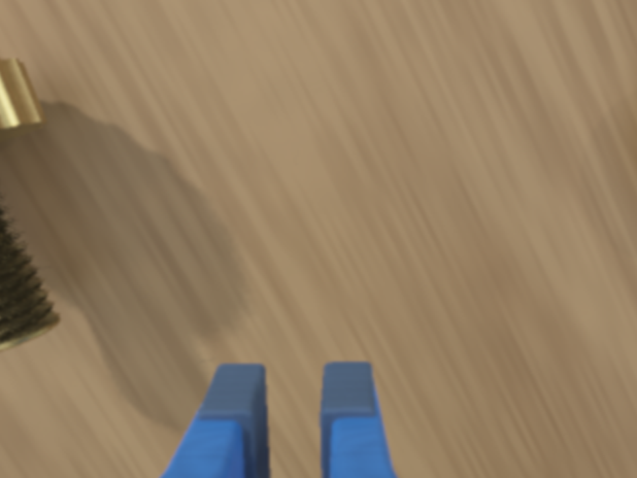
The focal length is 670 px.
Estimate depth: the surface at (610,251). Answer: 19.7 cm
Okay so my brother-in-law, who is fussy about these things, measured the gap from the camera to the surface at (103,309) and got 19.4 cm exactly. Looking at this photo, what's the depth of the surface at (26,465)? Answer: 20.2 cm
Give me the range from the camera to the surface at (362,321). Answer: 19.6 cm
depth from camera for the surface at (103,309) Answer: 19.4 cm
